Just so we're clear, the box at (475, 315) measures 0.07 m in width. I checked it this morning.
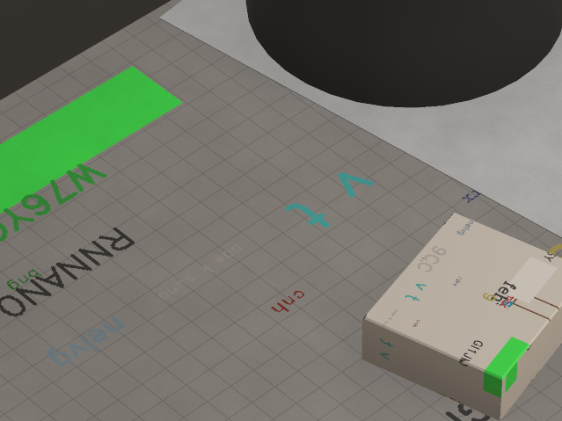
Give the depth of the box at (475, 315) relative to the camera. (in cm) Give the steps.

Physical size ≈ 7.0 cm (given)
Edge pixels: (396, 279), (555, 350)
Size in pixels = √((555 − 396)² + (350 − 279)²) = 174 px
Focal length ≈ 3180 px
Distance from the camera = focal length × physical size / size in pixels = 3180 × 7.0 / 174 = 127.9 cm
